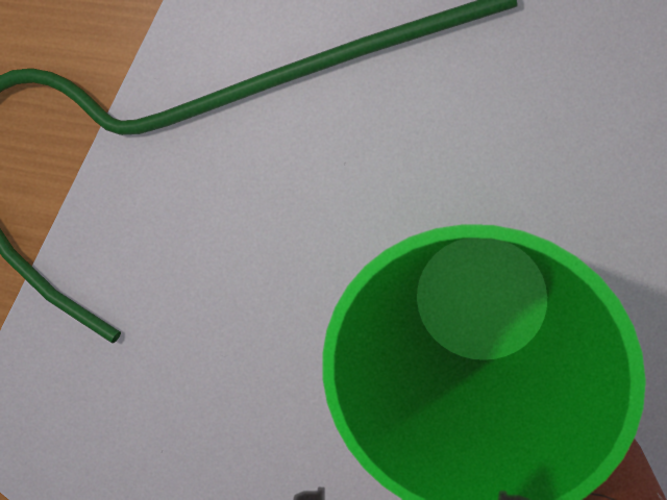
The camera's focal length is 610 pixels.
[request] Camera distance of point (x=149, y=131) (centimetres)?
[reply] 24.7
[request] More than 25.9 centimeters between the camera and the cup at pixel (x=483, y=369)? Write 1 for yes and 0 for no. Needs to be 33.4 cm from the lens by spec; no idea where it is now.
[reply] 0
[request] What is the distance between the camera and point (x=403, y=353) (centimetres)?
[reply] 20.1
